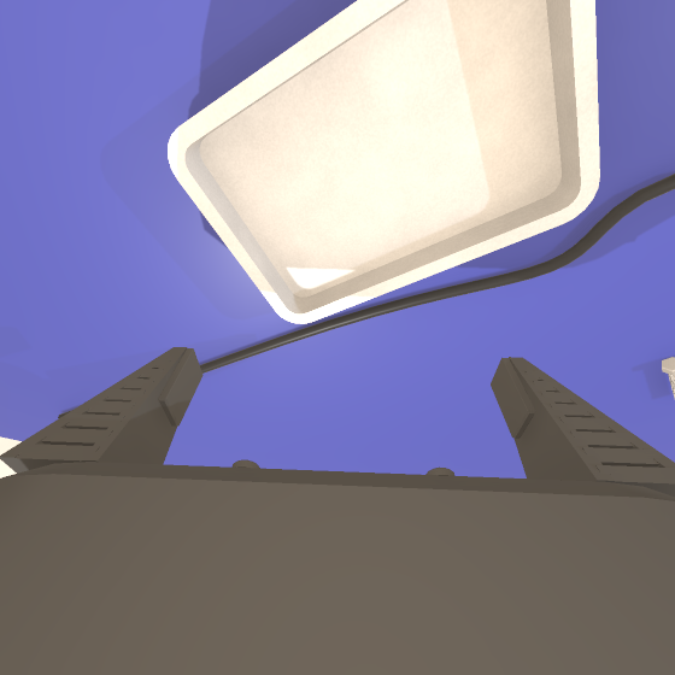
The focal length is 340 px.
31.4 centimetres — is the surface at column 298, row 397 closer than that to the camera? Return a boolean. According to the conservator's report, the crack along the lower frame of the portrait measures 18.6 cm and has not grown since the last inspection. True.
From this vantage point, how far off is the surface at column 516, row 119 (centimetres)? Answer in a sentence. The camera depth at the surface at column 516, row 119 is 10.5 centimetres.
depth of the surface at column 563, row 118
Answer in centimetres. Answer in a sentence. Seen from the camera, the surface at column 563, row 118 lies at a depth of 10.1 centimetres.
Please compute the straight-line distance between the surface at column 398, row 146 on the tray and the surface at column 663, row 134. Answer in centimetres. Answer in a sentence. A string stretched from the surface at column 398, row 146 on the tray to the surface at column 663, row 134 would measure 8.4 centimetres.
